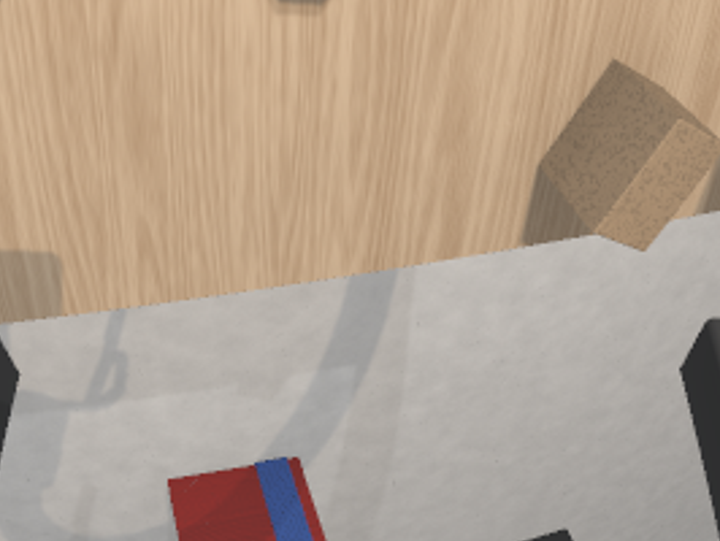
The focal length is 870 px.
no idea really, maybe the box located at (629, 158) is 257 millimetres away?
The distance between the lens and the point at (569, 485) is 2389 millimetres.
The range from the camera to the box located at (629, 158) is 389 millimetres.
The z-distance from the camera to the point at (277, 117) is 375 millimetres.
